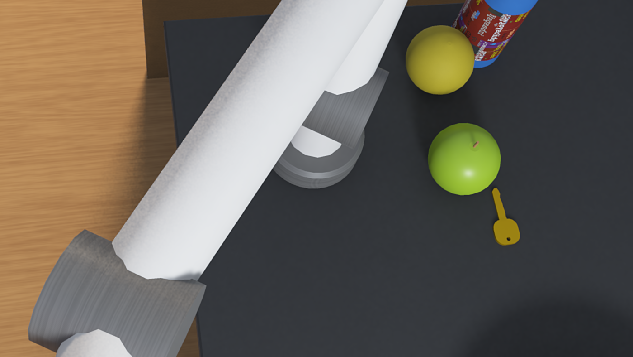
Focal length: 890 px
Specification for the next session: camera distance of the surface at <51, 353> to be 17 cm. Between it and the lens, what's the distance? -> 146.4 cm
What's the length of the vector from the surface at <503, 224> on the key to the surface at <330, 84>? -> 25.1 cm
